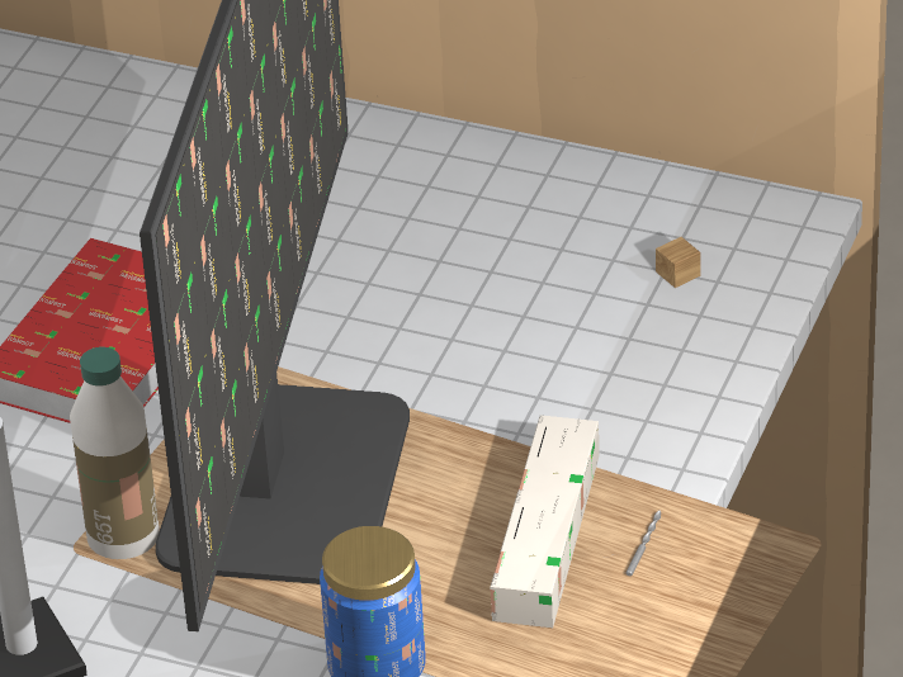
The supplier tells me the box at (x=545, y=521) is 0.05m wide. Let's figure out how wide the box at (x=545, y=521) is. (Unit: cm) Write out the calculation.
True span ~ 5.0 cm, as given
So the width is 5.0 cm.
